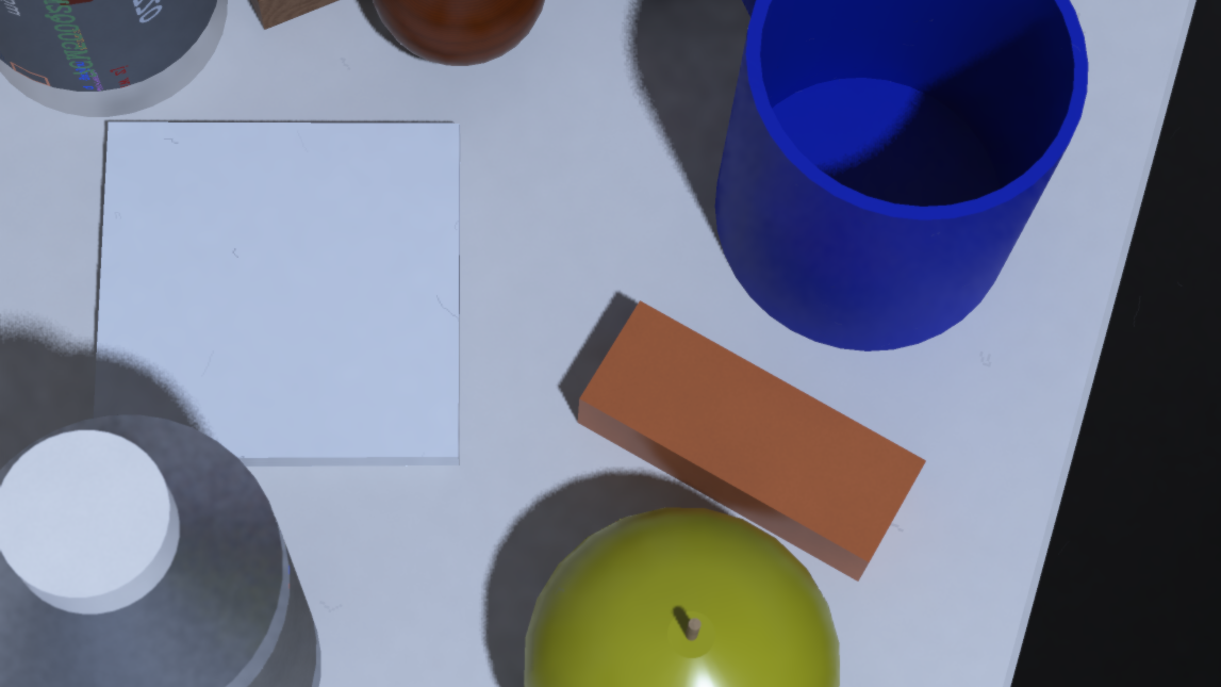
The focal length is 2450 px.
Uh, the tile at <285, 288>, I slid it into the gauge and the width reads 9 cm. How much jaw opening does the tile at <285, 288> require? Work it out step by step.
Actual size = 9.0 cm (given)
So the width is 9.0 cm.
